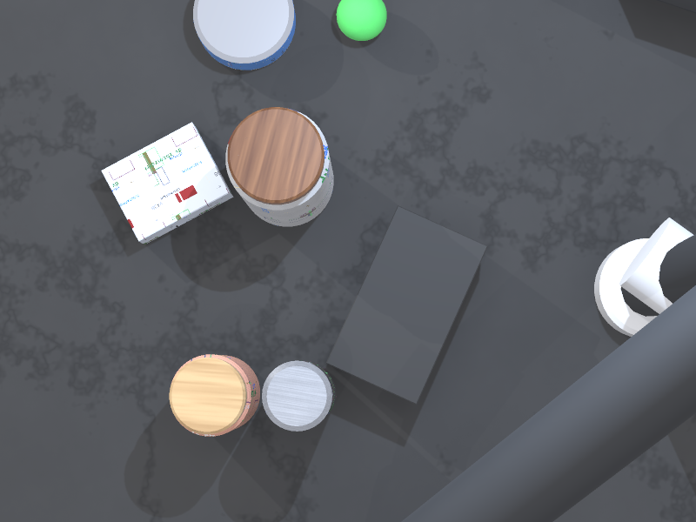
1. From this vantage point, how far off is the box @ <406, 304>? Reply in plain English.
The camera is 1.121 metres from the box @ <406, 304>.
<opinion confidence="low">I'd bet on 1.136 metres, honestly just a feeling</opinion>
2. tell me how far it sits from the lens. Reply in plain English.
Approximately 1.121 metres.
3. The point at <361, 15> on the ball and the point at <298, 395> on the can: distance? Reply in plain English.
I get 0.329 metres.
